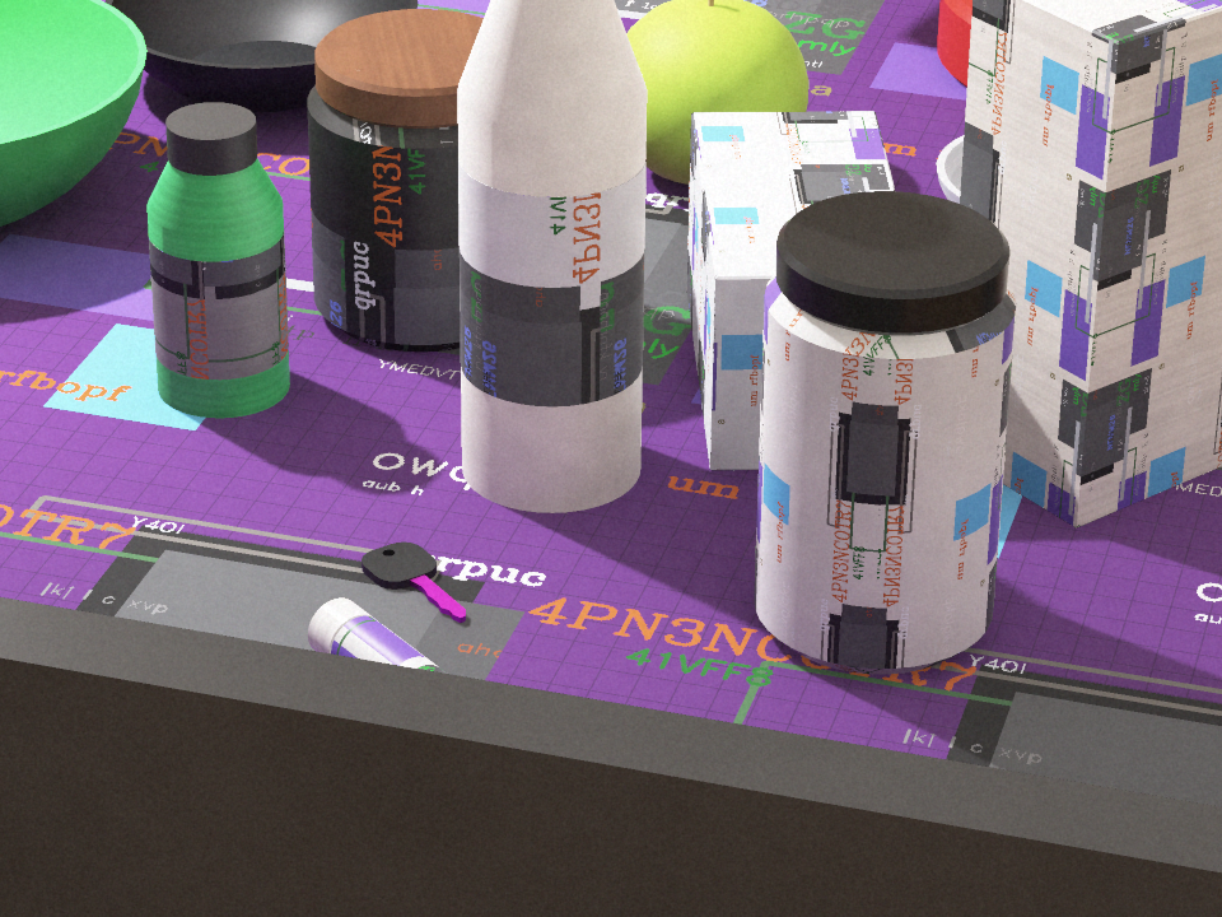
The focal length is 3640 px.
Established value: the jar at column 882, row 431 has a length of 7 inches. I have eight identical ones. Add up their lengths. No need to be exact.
Going by the figure you gave, it's 56 inches.
